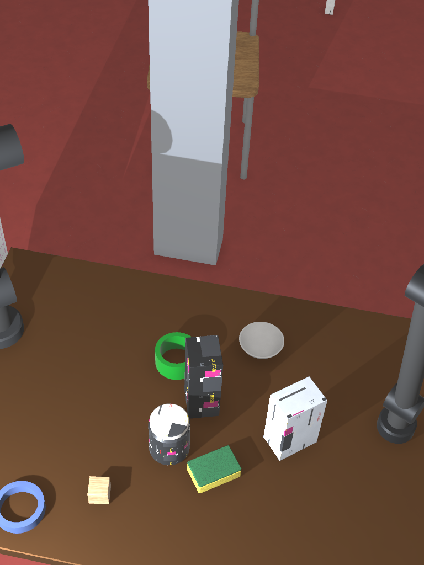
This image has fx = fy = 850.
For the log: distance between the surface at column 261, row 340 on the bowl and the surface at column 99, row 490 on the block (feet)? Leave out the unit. 1.7
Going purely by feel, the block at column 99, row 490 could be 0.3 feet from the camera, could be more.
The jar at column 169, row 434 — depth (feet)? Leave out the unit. 5.5
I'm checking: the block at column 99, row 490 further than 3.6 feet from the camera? Yep.
